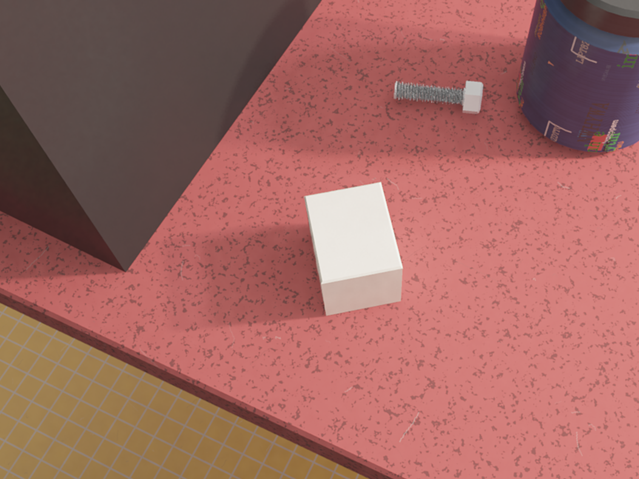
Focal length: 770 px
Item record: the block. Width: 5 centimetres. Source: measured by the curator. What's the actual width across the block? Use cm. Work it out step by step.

Real span ≈ 5.0 cm (given)
So the width is 5.0 cm.
